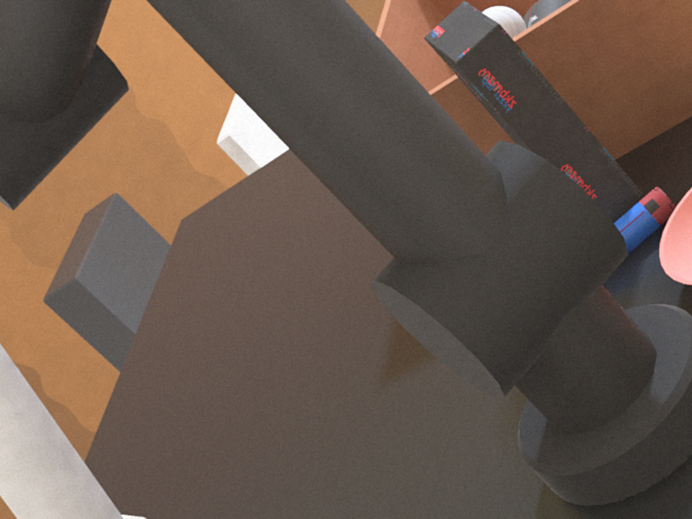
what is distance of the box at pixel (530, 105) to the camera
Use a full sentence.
In camera coordinates, the box at pixel (530, 105) has a depth of 104 cm.
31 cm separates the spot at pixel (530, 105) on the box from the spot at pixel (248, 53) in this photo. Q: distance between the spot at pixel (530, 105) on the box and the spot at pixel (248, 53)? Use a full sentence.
The distance from the spot at pixel (530, 105) on the box to the spot at pixel (248, 53) is 31 cm.
